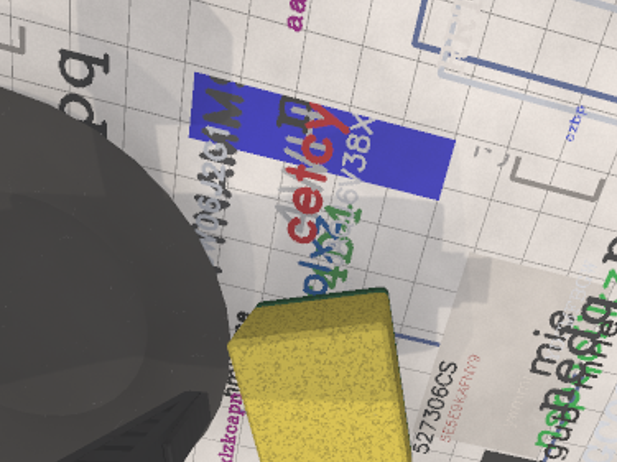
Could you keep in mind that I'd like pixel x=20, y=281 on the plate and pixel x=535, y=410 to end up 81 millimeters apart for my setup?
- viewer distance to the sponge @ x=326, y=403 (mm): 165
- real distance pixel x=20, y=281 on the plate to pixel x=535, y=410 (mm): 235
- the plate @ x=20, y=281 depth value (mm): 217
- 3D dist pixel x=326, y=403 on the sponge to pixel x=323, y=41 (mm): 132
